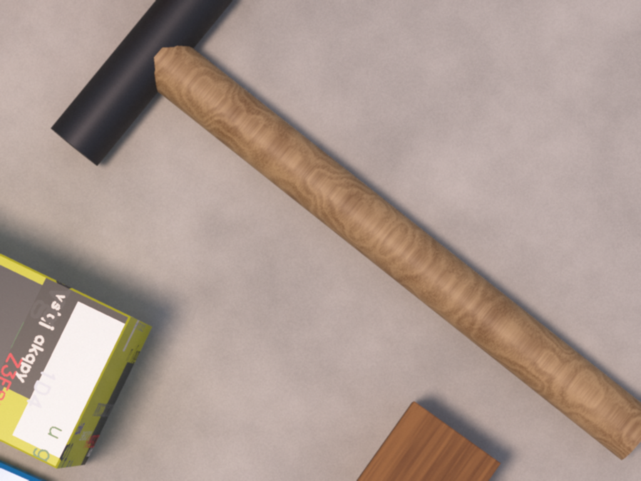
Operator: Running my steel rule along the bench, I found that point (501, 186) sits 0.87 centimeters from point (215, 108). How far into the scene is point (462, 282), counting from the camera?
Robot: 76.7 centimeters.
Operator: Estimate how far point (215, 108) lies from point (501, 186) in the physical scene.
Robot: That 0.87 centimeters doesn't fit this picture. I'd estimate 13.2 centimeters.
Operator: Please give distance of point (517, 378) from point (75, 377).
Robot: 19.9 centimeters.
